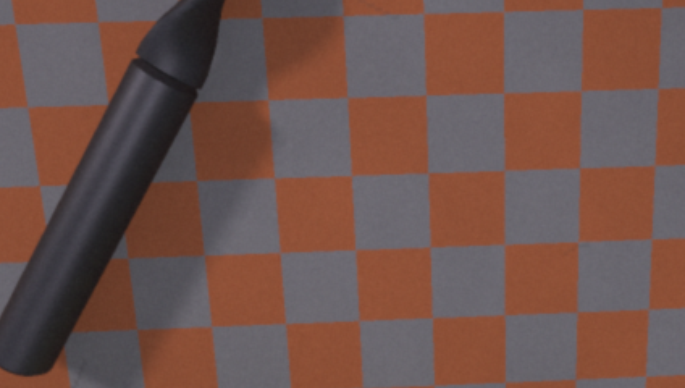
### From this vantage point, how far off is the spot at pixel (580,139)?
12.9 centimeters.

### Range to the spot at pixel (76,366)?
14.2 centimeters.

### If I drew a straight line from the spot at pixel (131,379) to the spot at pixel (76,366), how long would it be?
0.9 centimeters.

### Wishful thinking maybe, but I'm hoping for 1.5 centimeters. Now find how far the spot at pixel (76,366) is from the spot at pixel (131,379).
0.9 centimeters.

